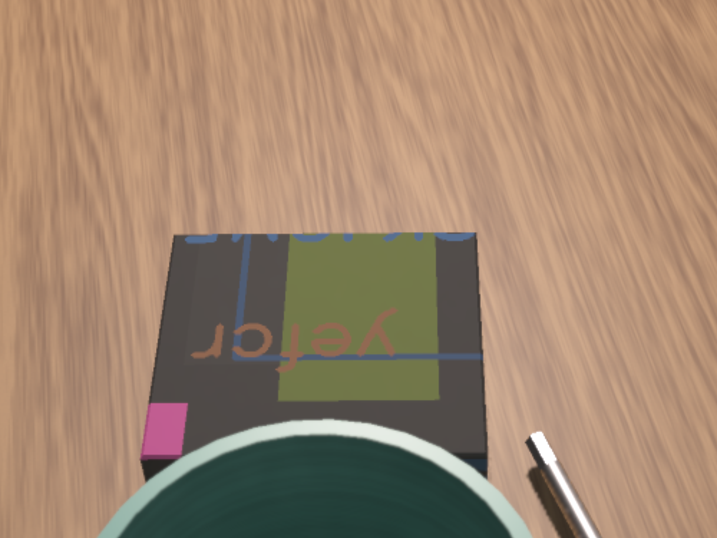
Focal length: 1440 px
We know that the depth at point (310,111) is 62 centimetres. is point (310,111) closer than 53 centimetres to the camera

No

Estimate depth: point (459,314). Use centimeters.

49.3

